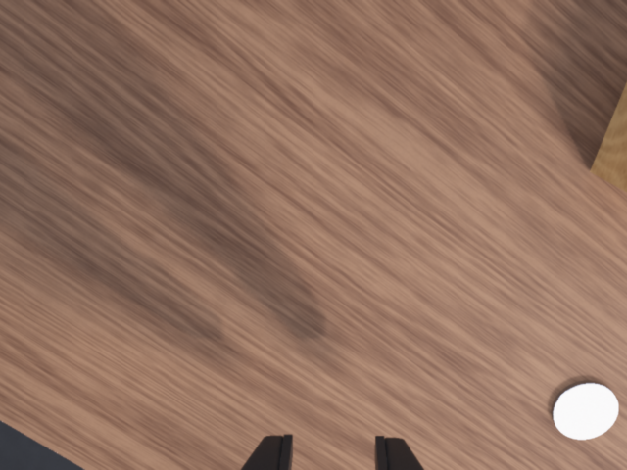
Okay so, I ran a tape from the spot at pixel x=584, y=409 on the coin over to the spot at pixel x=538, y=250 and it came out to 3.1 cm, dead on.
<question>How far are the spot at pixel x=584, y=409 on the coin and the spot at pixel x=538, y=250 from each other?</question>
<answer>3.1 cm.</answer>
